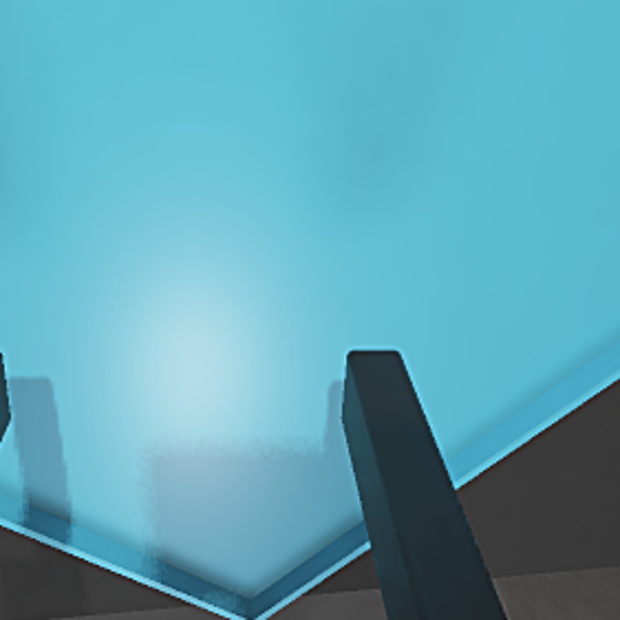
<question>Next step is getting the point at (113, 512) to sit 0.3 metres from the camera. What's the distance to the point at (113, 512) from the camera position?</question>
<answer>0.218 metres</answer>
